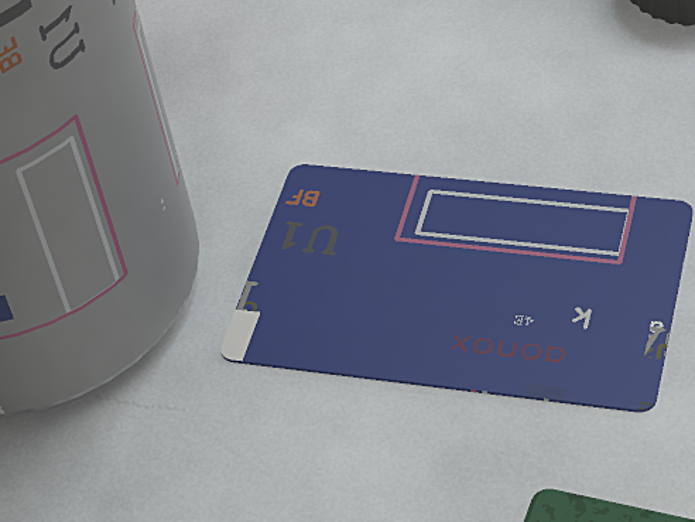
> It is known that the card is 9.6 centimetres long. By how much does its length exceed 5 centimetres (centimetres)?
That would be 4.6 centimetres.
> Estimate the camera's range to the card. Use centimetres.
44.3 centimetres from the camera.
